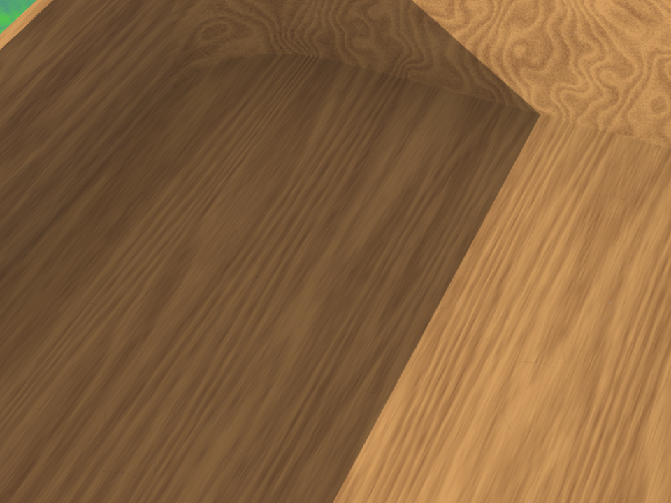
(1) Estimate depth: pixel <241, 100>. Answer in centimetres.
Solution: 44.6
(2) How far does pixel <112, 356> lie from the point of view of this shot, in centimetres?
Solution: 36.5
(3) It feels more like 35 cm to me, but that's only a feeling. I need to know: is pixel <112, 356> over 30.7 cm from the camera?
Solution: Yes
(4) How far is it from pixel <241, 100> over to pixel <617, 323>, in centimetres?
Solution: 12.3
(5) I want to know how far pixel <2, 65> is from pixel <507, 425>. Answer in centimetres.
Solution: 13.2
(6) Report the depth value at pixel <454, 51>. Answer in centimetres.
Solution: 44.8
